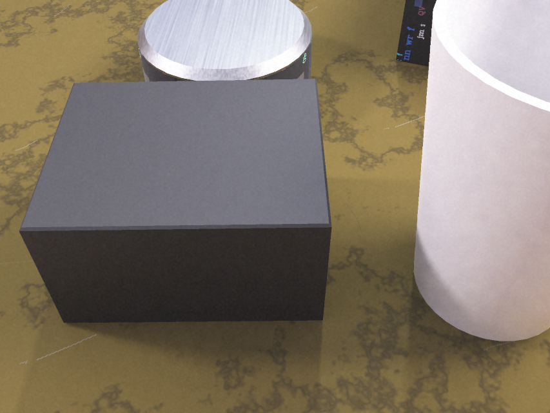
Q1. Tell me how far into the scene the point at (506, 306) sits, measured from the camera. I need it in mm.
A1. 190mm

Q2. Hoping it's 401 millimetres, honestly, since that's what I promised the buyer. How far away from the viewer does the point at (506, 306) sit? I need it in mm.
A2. 190mm

